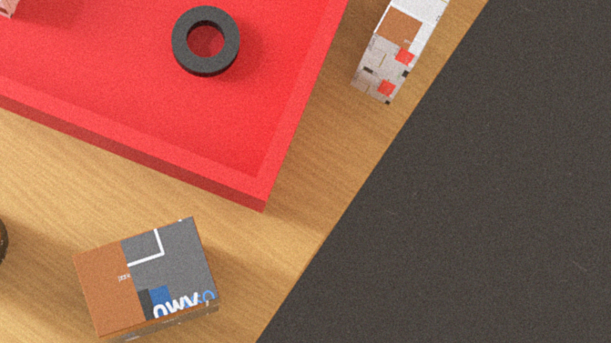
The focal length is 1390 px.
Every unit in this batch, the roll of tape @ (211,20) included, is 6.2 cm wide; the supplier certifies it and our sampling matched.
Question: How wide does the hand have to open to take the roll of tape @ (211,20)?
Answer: 6.2 cm.

